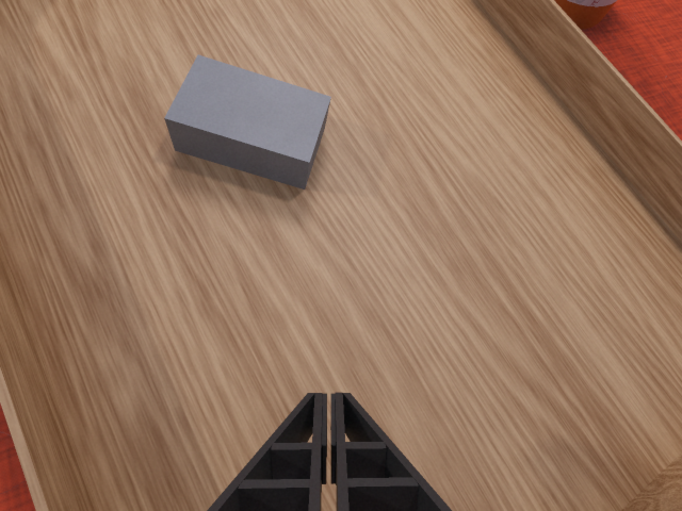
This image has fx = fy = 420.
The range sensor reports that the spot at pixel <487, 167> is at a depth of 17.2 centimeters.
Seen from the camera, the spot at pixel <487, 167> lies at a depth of 17.2 centimeters.
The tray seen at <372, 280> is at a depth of 14.5 centimeters.
